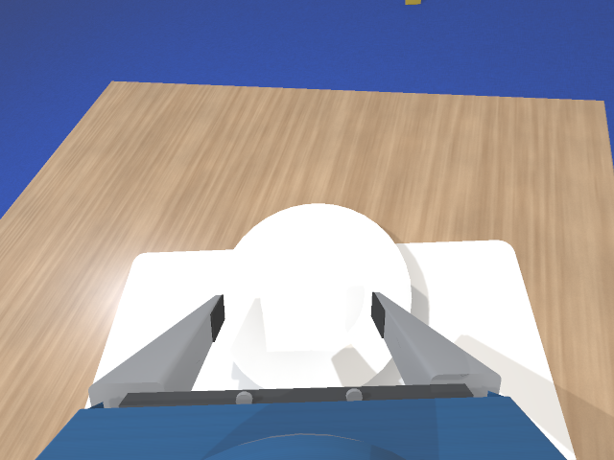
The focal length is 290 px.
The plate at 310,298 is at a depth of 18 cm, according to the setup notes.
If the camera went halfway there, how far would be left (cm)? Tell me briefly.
It works out to 9 cm.

